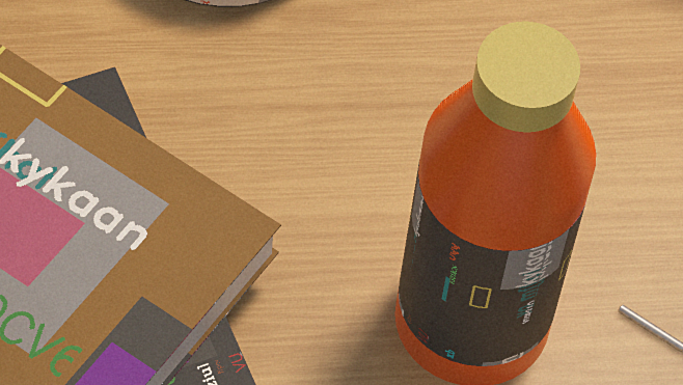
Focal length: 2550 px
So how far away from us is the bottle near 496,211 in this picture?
757mm.

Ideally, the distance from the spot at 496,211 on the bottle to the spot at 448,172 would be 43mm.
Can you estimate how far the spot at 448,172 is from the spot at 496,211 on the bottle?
18mm.

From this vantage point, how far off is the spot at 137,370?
806mm.

